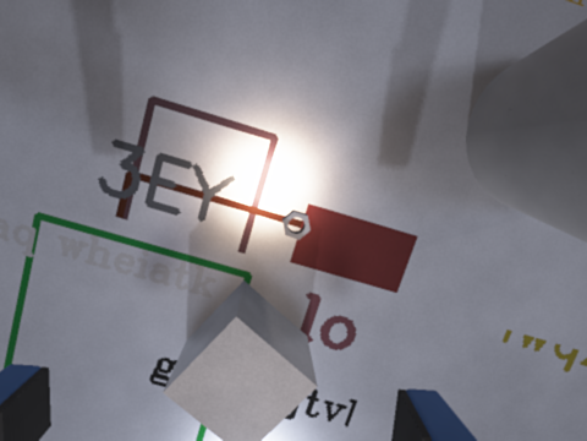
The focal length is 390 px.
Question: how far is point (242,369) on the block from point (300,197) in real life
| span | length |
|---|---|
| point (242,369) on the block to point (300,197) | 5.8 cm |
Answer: Using the given value, 5.8 cm.

